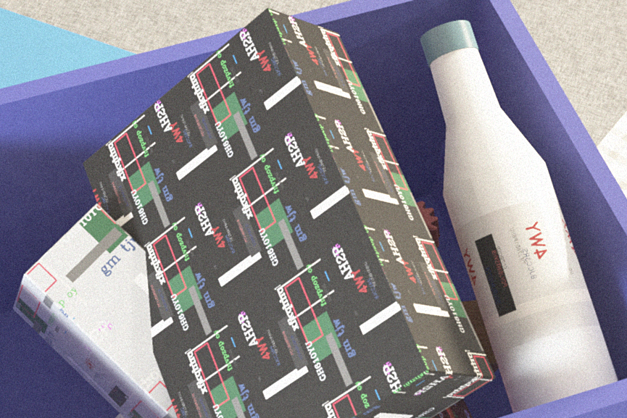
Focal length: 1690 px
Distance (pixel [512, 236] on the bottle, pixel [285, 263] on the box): 0.147 m
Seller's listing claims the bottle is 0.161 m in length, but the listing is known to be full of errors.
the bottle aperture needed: 0.059 m
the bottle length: 0.225 m
